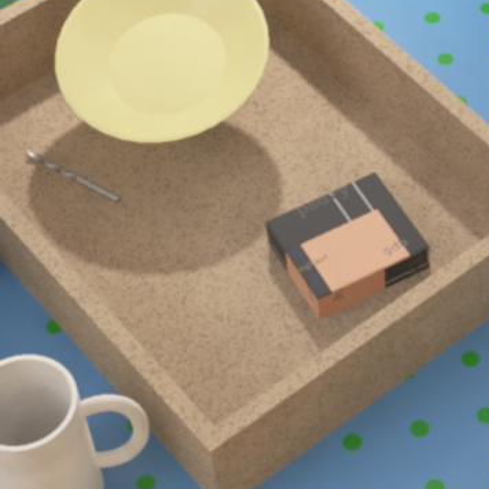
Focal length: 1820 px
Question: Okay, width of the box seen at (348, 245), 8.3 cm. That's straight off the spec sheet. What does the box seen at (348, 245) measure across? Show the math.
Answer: Real span ≈ 8.3 cm (as stated)
There's nothing to calculate: the width is 8.3 cm.
